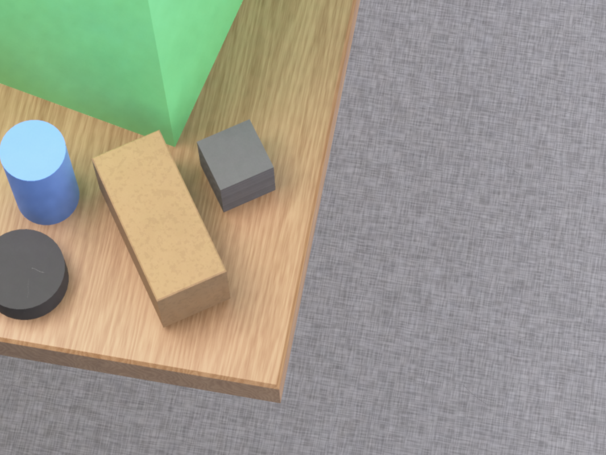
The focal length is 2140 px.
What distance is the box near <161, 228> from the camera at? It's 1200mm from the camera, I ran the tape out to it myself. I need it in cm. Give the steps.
Distance ≈ 120.0 cm, as given
There's nothing to calculate: the depth is 120.0 cm.
